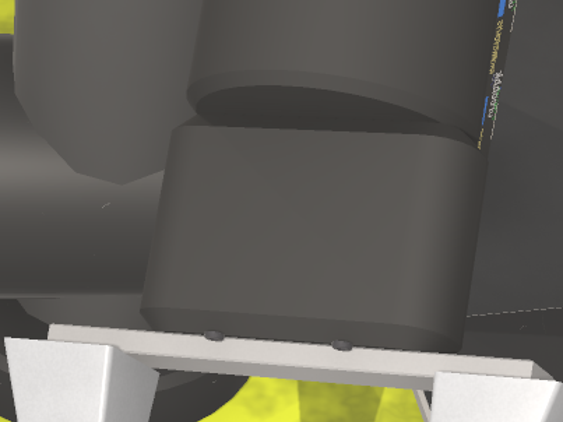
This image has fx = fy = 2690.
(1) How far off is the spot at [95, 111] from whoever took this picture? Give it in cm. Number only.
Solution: 102.8
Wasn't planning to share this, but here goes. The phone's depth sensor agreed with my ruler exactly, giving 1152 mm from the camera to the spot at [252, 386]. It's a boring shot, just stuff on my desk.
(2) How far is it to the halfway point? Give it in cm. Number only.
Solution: 57.6
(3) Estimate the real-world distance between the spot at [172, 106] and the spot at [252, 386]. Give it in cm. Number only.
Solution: 16.8
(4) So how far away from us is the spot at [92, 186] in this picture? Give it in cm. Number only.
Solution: 105.5
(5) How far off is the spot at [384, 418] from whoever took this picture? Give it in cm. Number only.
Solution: 114.5
